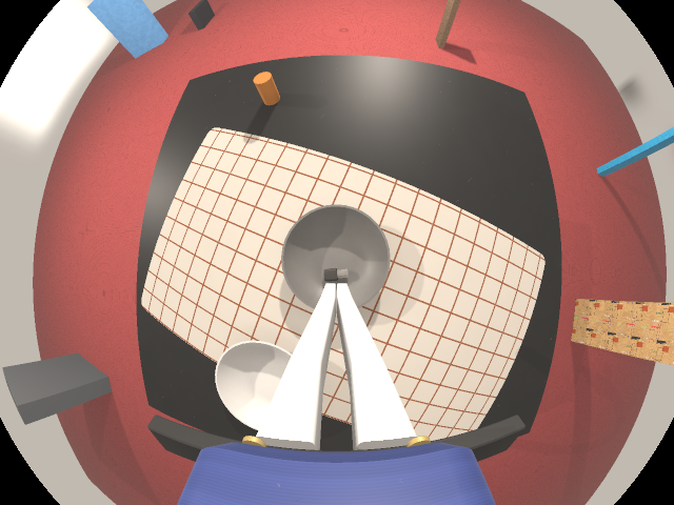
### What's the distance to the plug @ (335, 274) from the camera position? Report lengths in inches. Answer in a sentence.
Its depth is about 12.3 inches.

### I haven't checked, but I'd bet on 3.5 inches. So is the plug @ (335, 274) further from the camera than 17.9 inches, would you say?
Nope

